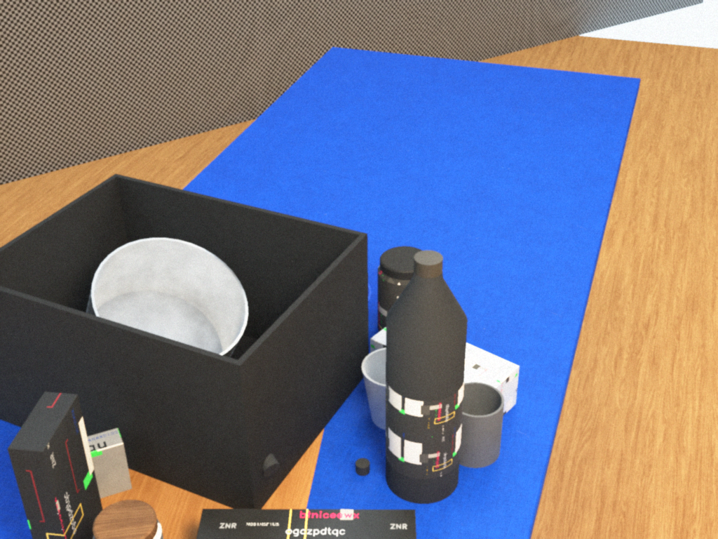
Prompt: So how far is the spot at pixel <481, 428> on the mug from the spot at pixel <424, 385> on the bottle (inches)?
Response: 5.8 in.

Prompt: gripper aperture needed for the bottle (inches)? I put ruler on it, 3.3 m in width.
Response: It looks closer to 3.3 in, so I'd double-check that 3.3 m.

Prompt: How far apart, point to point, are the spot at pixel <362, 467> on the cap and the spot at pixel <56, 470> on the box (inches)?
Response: 14.3 in.

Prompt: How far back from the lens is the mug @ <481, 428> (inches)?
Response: 44.8 in.

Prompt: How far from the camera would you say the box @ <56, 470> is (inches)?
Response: 38.5 in.

